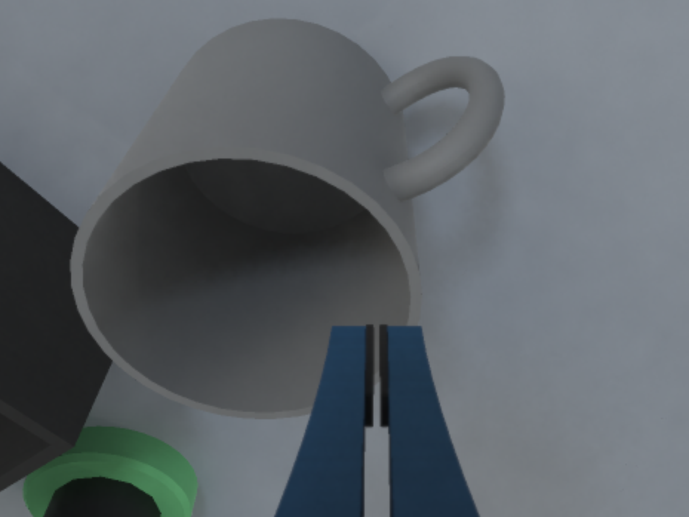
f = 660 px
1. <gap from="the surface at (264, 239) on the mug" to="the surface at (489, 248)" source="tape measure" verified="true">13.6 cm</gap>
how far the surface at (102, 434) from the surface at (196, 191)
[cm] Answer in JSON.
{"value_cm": 23}
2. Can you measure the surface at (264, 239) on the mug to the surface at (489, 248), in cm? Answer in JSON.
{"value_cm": 13.6}
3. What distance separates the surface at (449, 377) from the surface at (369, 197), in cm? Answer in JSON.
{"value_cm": 27.6}
